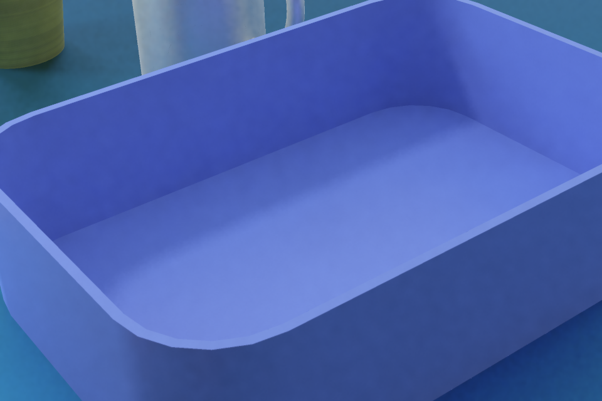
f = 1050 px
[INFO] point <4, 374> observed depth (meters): 0.418
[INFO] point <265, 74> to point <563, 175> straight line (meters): 0.157
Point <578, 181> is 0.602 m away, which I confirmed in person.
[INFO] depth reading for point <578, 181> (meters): 0.602
